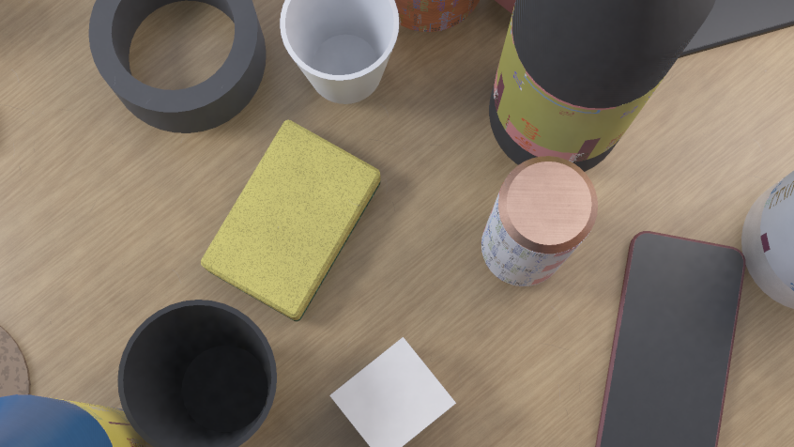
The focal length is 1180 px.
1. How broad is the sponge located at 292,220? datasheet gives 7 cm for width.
From what you told me, 7 cm.
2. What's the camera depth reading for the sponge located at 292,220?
Depth: 72 cm.
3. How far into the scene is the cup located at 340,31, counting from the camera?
The camera is 75 cm from the cup located at 340,31.
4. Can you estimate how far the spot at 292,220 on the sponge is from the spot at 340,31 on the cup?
13 cm
